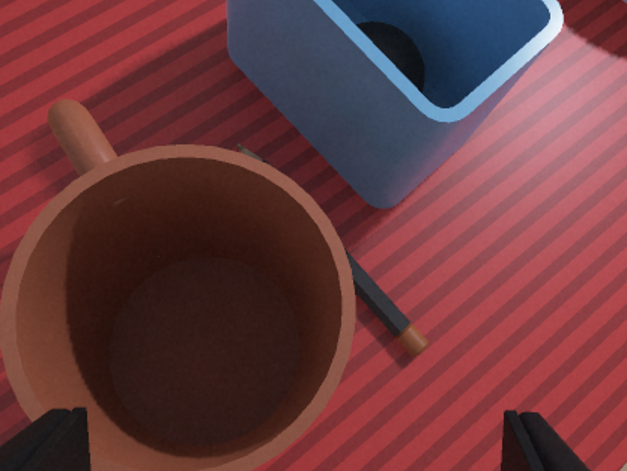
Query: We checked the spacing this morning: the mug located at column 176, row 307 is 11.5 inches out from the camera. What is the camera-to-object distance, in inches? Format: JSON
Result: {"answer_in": 11.5}
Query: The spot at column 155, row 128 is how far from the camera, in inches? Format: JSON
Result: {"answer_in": 12.4}
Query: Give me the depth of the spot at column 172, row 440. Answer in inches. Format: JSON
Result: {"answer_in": 11}
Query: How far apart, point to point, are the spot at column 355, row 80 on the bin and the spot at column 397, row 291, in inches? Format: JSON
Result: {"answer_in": 4.3}
